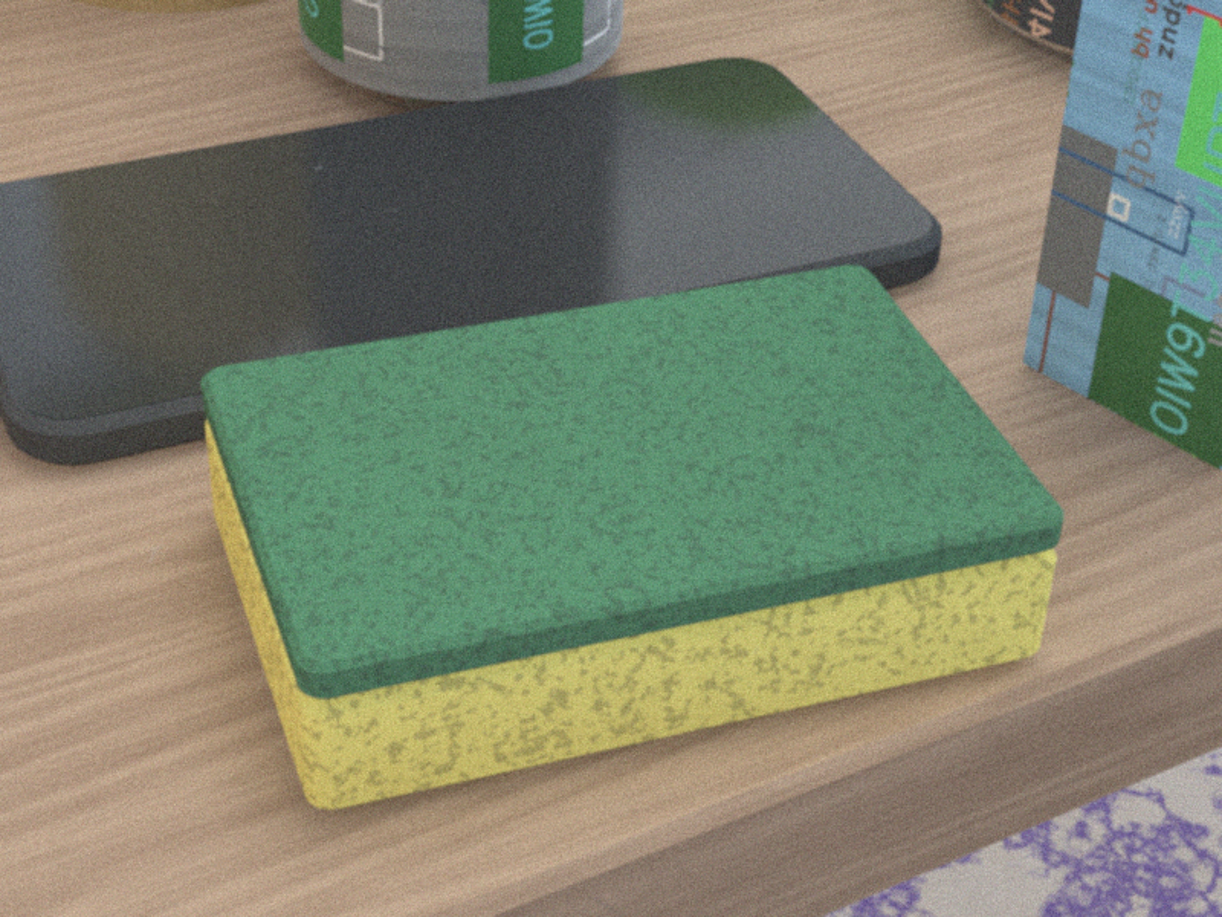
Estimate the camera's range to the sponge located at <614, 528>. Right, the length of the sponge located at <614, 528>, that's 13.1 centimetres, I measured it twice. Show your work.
Real size ~ 13.1 cm (your figure)
Opposite edges: (241, 595), (998, 429)
Apparent size = sqrt((998 - 241)**2 + (595 - 429)**2) = 775 px
Focal length ~ 2250 px
Depth = focal length * real size / apparent size = 2250 * 13.1 / 775 = 38.0 cm
